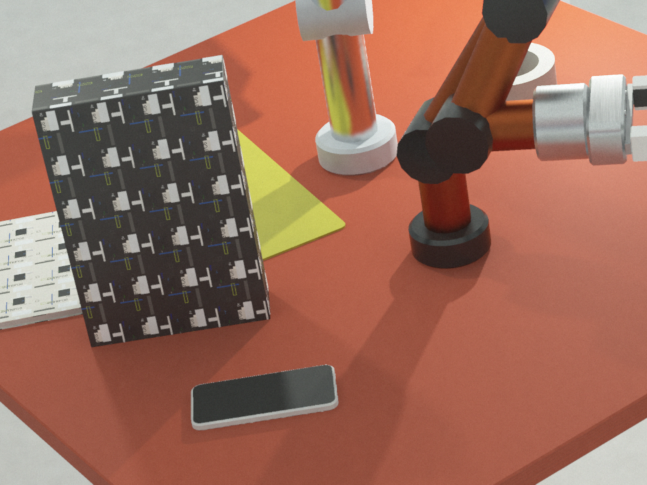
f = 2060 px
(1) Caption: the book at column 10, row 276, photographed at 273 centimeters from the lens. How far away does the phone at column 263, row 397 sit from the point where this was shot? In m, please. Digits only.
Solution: 2.41
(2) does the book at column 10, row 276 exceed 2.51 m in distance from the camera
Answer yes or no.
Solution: yes
